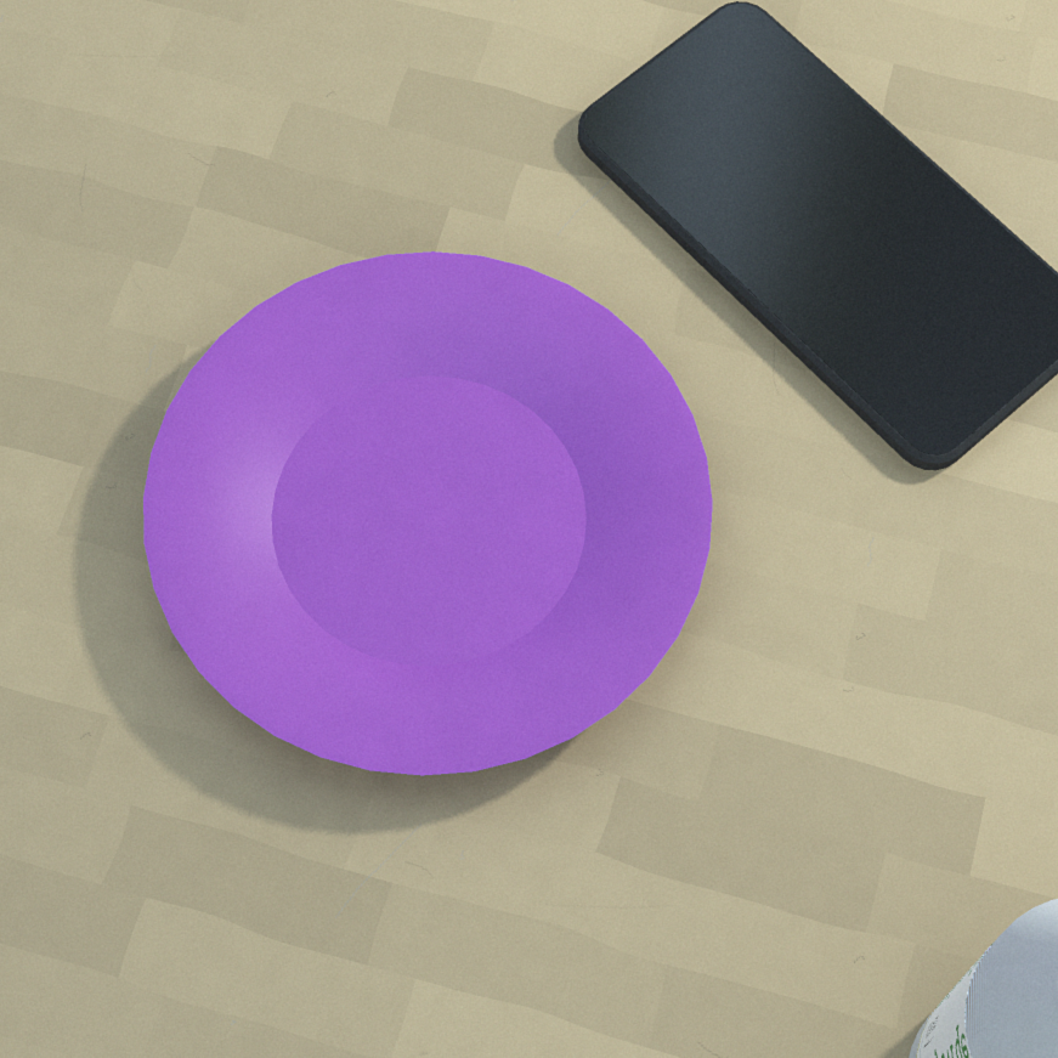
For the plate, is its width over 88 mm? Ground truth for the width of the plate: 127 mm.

Yep

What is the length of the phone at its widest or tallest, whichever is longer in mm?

About 126 mm

